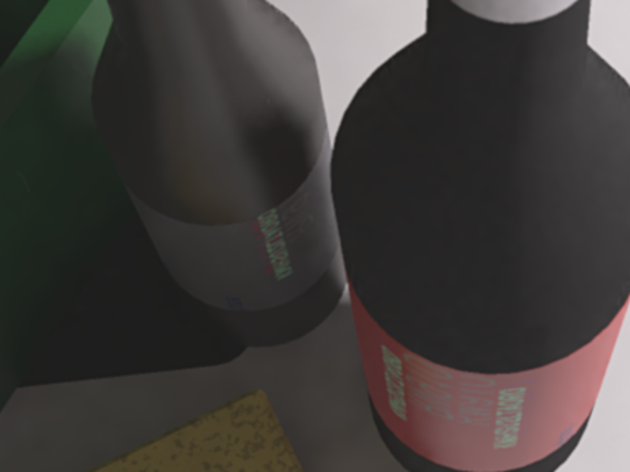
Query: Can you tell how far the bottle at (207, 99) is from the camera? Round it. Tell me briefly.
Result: 39 cm from the camera.
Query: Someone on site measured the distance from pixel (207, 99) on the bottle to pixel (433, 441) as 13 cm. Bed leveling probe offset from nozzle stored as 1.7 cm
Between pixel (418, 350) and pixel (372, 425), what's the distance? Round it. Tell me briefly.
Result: 15 cm
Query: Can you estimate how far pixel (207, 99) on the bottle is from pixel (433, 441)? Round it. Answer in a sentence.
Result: I'll go with the given 13 cm.
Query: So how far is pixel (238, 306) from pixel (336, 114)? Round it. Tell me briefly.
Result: 10 cm
